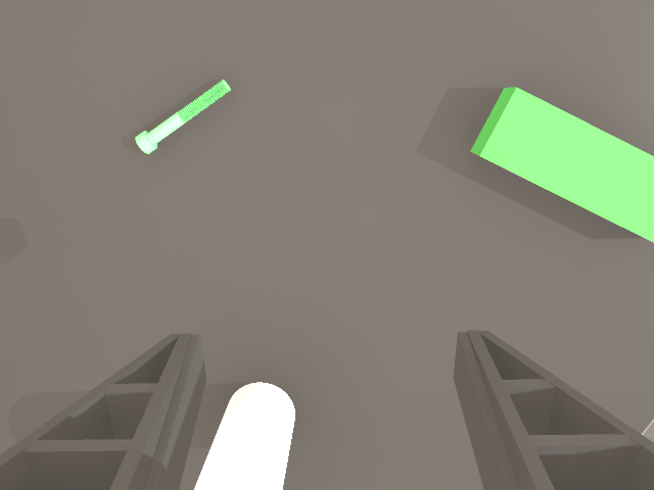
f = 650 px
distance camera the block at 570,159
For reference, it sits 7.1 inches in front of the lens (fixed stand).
7.1 inches
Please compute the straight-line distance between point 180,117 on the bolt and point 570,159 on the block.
approx. 4.4 inches
